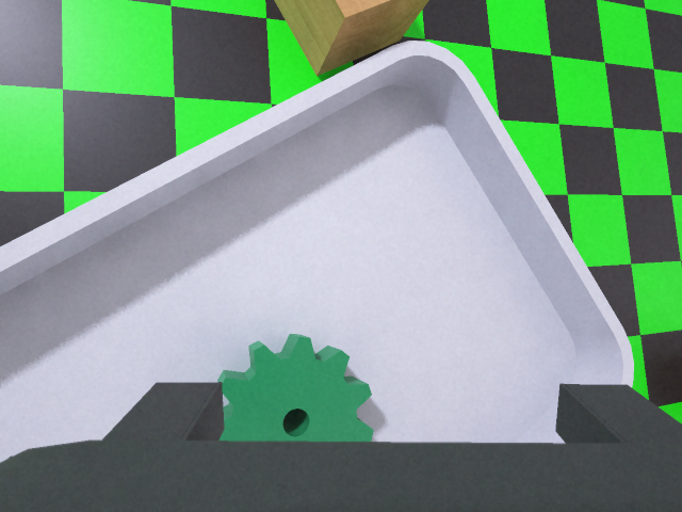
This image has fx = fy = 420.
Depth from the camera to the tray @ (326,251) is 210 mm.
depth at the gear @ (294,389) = 177 mm.
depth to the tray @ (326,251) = 210 mm.
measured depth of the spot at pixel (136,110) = 194 mm.
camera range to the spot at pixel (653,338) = 274 mm.
